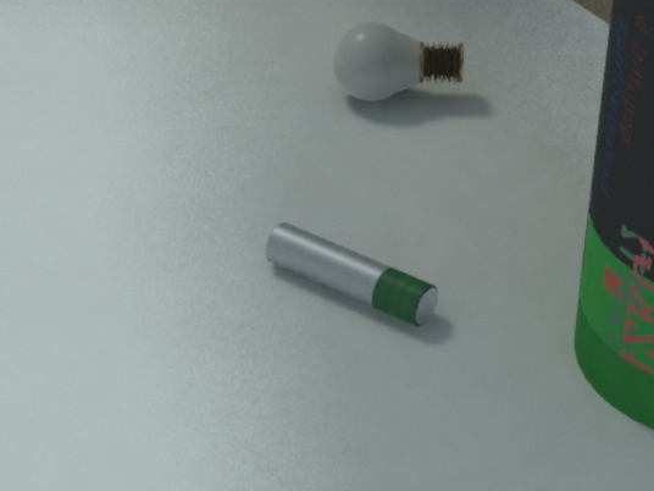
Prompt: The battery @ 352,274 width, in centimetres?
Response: Somewhere near 1 centimeter.

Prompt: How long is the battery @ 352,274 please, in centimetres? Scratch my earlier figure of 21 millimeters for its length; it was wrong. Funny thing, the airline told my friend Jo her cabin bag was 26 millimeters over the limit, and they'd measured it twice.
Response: 4.5 centimeters, roughly.

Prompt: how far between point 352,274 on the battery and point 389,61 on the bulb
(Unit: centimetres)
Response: approx 8.9 centimeters

